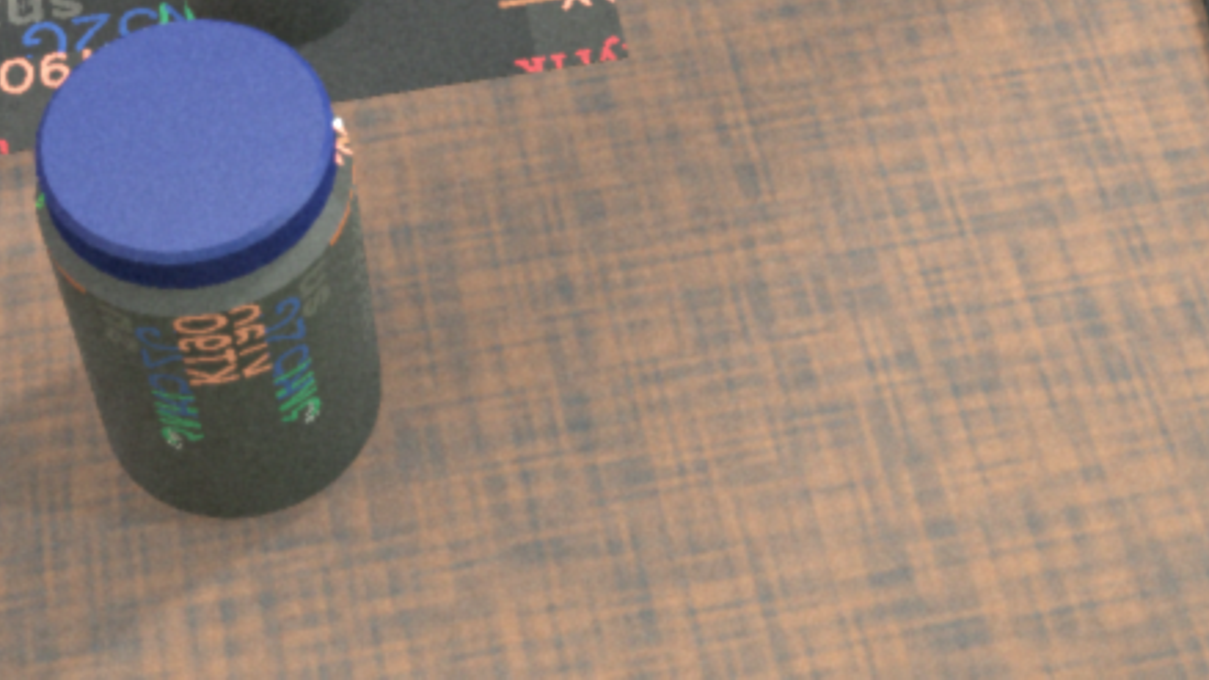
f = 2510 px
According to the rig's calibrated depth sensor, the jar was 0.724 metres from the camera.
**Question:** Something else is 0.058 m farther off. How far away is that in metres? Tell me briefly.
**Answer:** Going by the figure you gave, it's 0.782 m.

